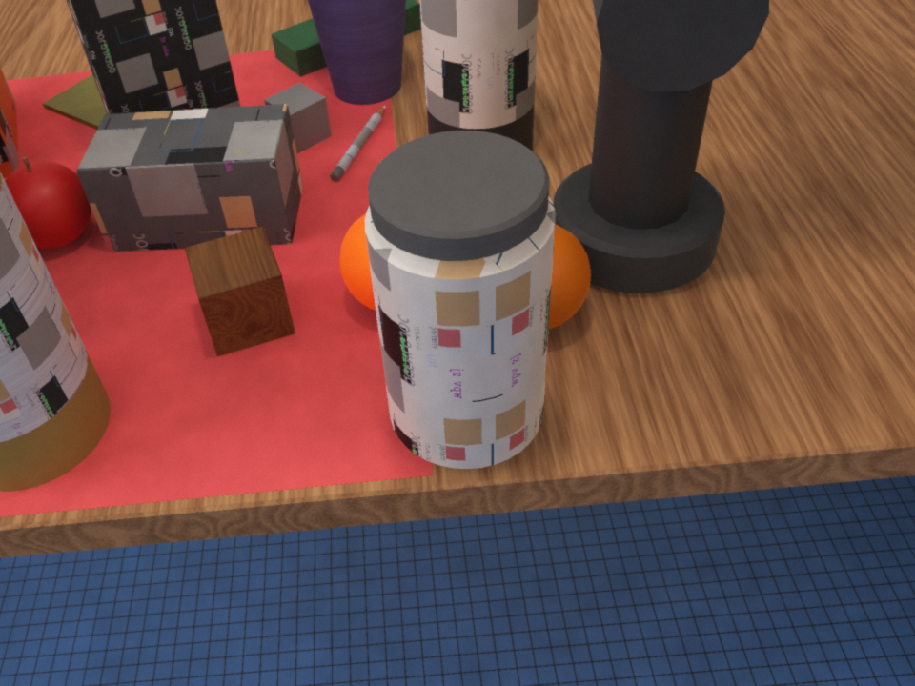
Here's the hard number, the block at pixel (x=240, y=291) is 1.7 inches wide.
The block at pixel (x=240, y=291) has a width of 1.7 inches.
